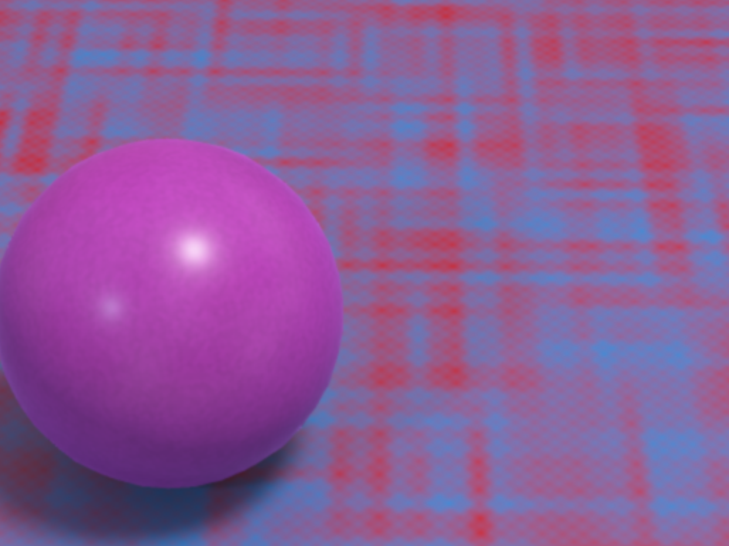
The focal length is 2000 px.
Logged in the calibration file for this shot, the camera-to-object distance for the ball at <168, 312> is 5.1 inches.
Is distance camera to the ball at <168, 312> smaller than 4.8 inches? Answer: Nope
